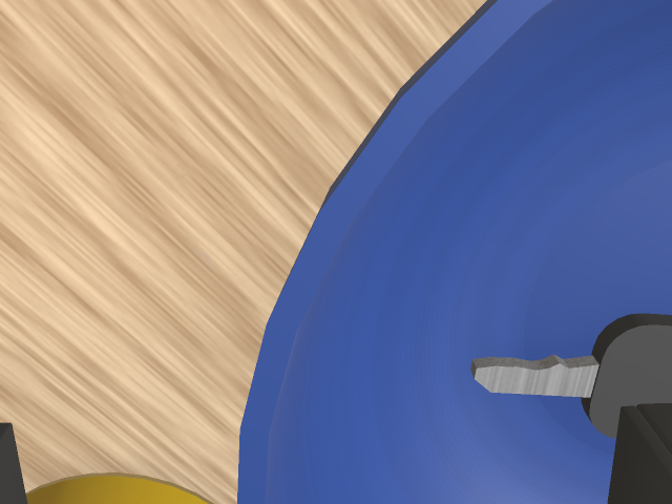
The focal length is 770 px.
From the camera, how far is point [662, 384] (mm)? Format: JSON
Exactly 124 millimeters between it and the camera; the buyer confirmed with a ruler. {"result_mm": 124}
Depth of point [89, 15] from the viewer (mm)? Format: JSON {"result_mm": 104}
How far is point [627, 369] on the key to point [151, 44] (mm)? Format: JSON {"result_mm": 87}
